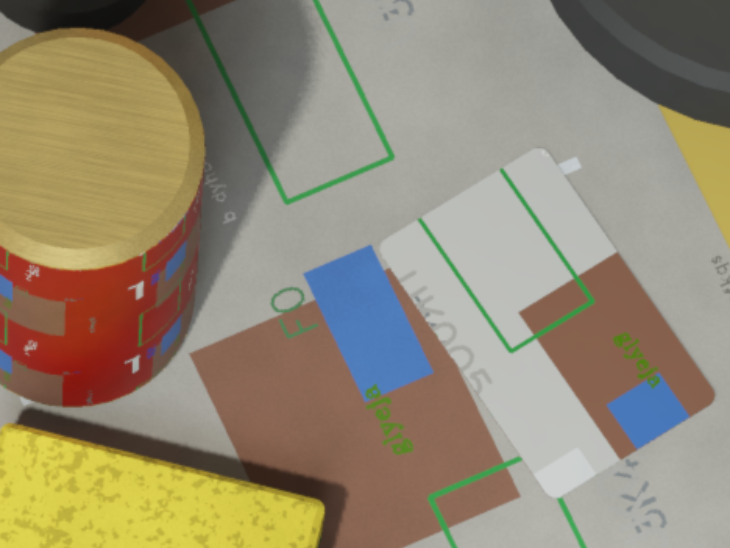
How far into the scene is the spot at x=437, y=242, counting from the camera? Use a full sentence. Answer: The spot at x=437, y=242 has a depth from the camera of 2.69 m.
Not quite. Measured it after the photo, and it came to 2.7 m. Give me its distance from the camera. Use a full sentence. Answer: The camera sees the spot at x=437, y=242 at a depth of 2.7 m.
